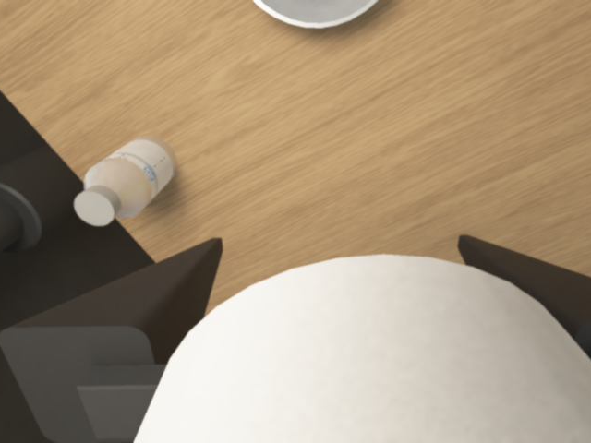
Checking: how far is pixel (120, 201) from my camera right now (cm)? 32.1
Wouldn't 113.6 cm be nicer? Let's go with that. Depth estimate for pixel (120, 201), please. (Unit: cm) 32.1
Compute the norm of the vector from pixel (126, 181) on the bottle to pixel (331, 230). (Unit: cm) 21.7
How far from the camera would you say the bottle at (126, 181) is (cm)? 32.7
